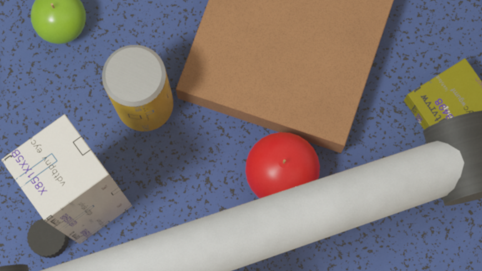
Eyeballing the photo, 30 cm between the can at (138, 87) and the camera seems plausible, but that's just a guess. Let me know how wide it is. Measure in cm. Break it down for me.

Depth ≈ 97.7 cm
Edges: (109, 98), (167, 78)
Span in the image = √((167 - 109)² + (98 - 78)²) = 61 px
Focal length ≈ 950 px
Physical span = depth × span in the image / focal length = 97.7 × 61 / 950 = 6.3 cm
